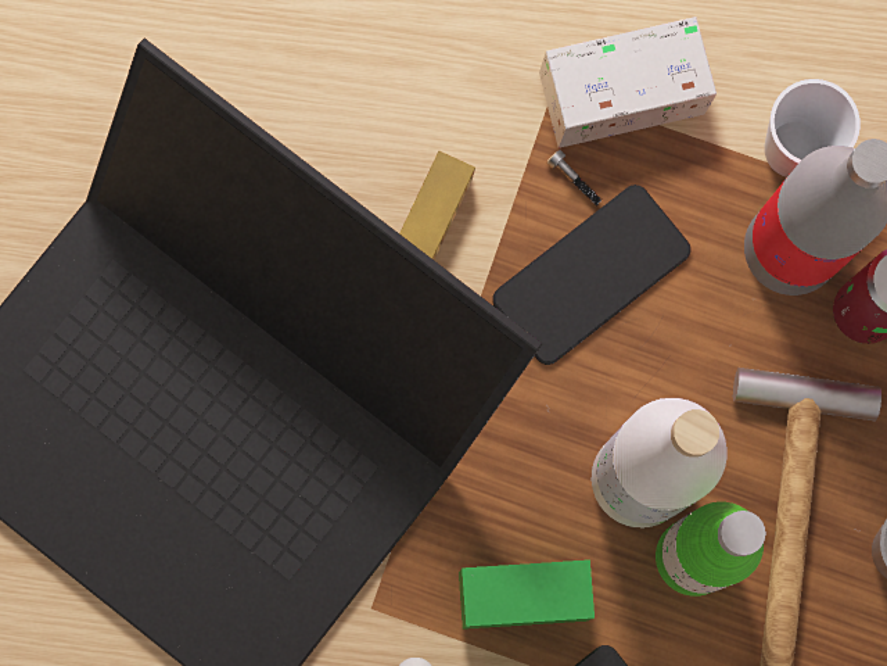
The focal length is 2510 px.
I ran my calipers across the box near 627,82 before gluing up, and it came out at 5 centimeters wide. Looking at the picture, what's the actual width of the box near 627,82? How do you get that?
Physical size = 5.0 cm (as stated)
So the width is 5.0 cm.
